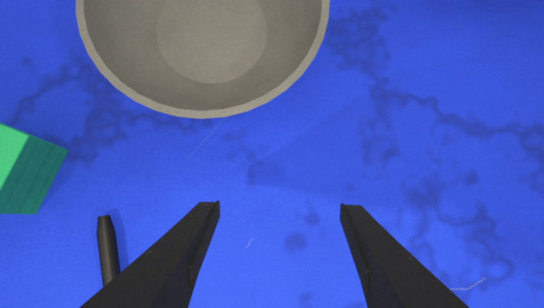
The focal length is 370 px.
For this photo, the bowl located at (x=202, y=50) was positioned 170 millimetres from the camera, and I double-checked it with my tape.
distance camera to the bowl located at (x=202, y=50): 170 millimetres
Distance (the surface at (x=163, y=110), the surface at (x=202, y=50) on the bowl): 46 millimetres
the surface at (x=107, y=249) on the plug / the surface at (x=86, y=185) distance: 30 millimetres
